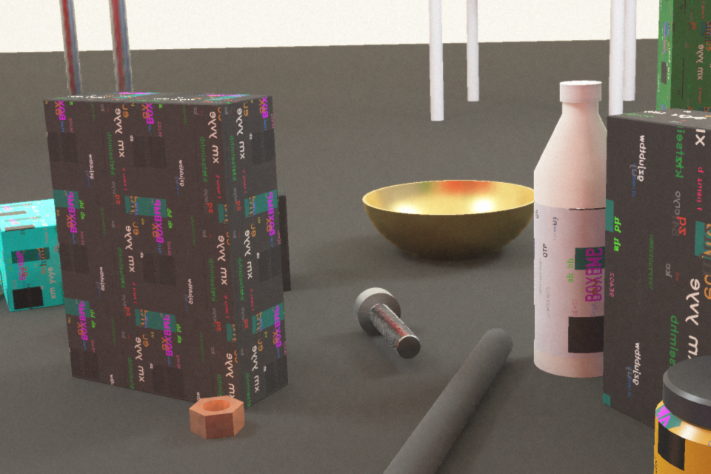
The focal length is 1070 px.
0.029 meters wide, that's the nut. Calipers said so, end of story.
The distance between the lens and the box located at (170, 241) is 0.606 meters.
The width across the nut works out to 0.029 meters.
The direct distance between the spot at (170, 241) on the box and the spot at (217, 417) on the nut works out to 0.105 meters.
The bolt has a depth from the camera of 0.695 meters.
